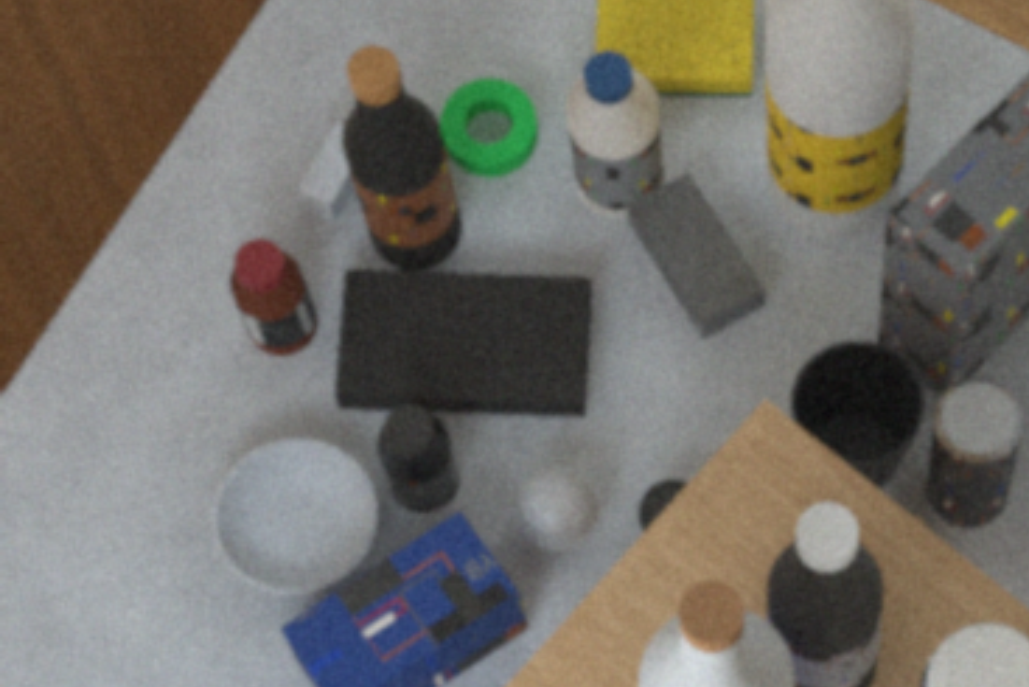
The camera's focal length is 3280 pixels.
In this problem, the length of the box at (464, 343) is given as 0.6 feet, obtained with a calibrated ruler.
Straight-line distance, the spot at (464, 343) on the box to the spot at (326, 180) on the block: 0.5 feet.
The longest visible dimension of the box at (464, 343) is 0.6 feet.
